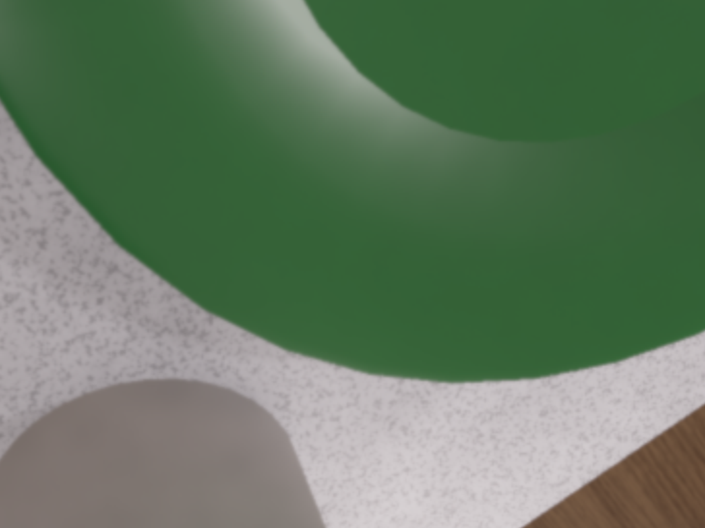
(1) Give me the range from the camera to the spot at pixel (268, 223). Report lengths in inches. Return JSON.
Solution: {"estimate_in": 5.6}
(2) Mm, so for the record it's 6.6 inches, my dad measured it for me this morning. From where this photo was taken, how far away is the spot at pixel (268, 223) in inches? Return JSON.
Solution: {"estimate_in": 6.6}
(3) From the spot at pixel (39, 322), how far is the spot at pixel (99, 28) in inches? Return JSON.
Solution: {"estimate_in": 3}
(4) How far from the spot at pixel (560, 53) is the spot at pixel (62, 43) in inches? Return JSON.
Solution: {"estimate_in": 4.4}
